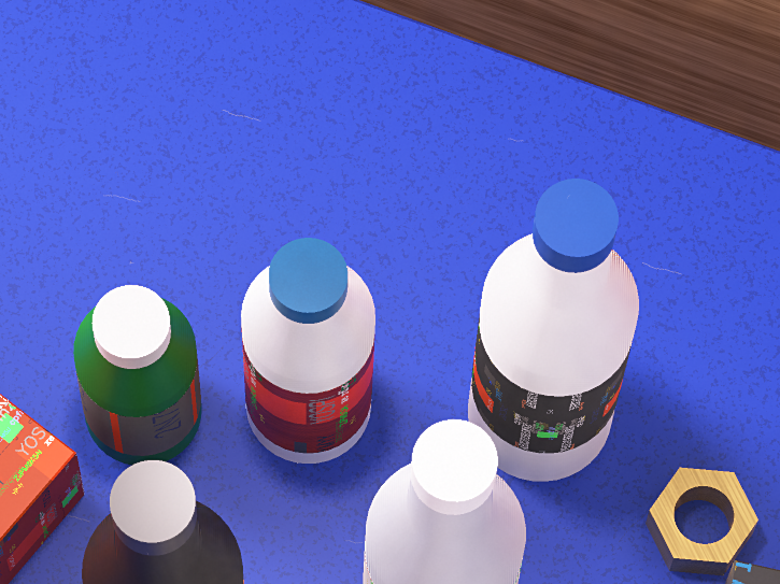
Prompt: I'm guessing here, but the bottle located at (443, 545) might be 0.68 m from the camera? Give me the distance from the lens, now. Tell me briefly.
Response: 1.38 m.

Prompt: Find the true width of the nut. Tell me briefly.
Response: About 0.04 m.

